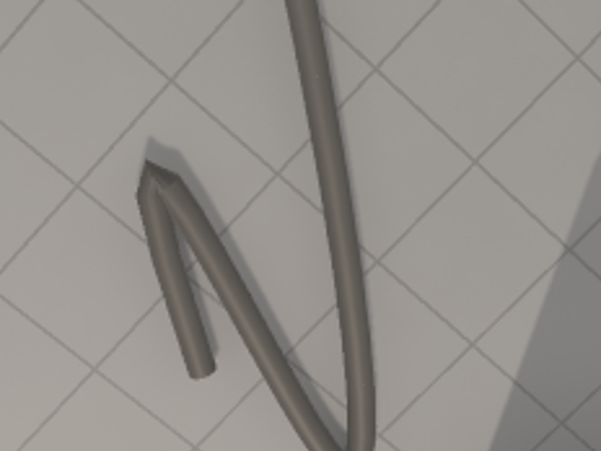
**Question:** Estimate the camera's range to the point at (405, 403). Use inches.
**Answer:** 12.2 in

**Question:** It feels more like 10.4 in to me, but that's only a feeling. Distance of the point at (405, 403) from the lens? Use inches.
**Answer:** 12.2 in

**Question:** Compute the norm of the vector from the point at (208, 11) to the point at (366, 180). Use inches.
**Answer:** 2.1 in

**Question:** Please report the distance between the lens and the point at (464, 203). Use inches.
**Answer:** 11.7 in

